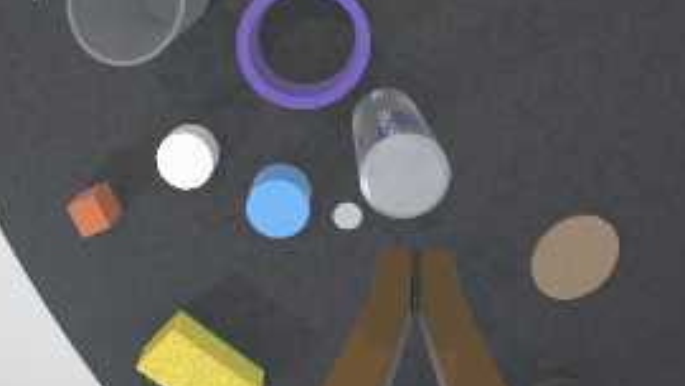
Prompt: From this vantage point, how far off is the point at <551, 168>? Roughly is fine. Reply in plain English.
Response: The point at <551, 168> is at a depth of 18 inches.

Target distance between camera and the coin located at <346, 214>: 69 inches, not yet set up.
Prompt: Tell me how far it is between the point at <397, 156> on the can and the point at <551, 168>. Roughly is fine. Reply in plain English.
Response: Measured in 3D, the distance from the point at <397, 156> on the can to the point at <551, 168> is 8 inches.

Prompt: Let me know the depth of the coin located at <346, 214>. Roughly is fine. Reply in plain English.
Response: The range from the camera to the coin located at <346, 214> is 18 inches.

